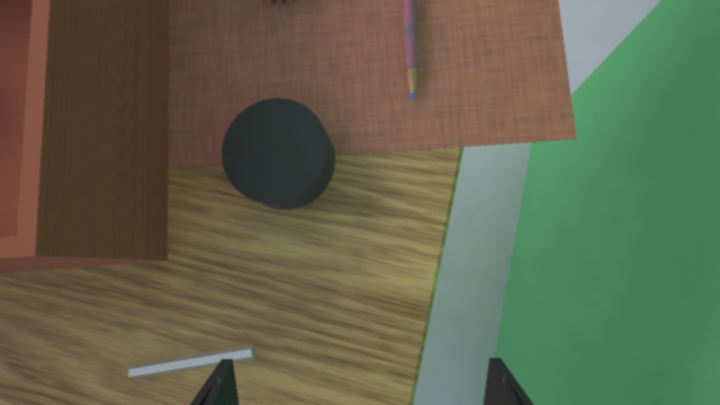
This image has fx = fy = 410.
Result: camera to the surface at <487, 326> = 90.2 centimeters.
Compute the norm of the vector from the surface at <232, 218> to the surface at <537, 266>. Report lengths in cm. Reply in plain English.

The segment joining the surface at <232, 218> and the surface at <537, 266> has a length of 65.7 centimeters.

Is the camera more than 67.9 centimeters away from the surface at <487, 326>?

Yes

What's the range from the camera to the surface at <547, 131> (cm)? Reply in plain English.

Along the camera's viewing axis, the surface at <547, 131> is 18.5 centimeters out.

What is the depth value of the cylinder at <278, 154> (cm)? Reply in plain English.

In camera coordinates, the cylinder at <278, 154> has a depth of 17.6 centimeters.

